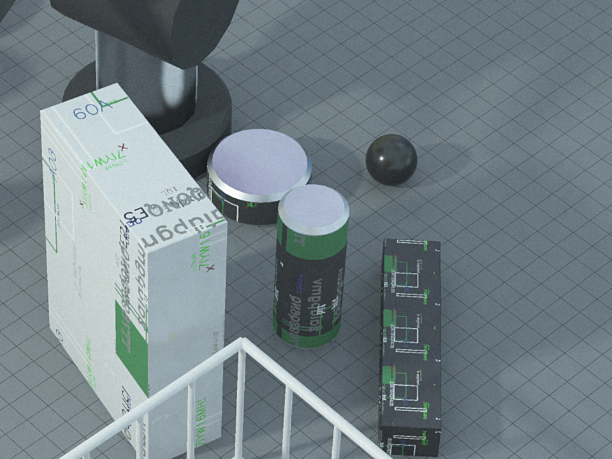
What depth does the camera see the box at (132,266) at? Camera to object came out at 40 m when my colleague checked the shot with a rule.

That 40 m doesn't fit this picture. I'd estimate 1.74 m.

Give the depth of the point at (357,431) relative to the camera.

around 1.72 m

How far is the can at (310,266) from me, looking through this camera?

around 1.89 m

